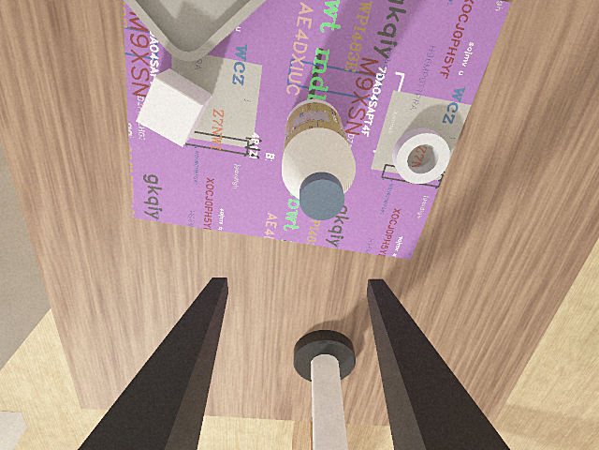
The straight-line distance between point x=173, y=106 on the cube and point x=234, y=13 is 10 cm.
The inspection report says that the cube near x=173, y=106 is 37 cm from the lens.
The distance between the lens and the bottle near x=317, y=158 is 29 cm.
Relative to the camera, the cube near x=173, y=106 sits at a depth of 37 cm.
